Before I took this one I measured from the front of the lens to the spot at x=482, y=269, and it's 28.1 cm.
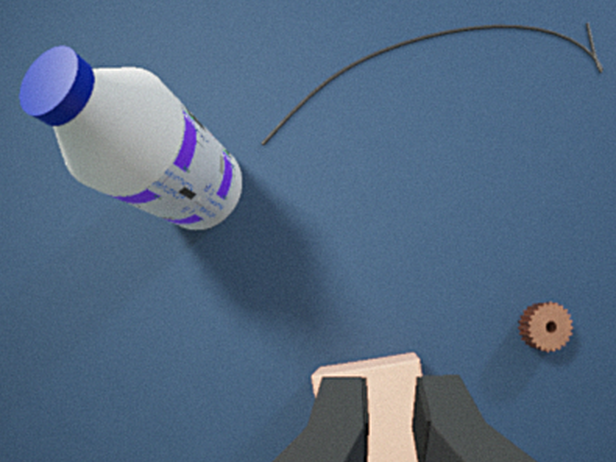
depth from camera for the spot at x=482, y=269 28.1 cm.
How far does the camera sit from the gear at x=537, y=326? 24.8 cm.
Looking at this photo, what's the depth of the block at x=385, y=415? 23.6 cm.
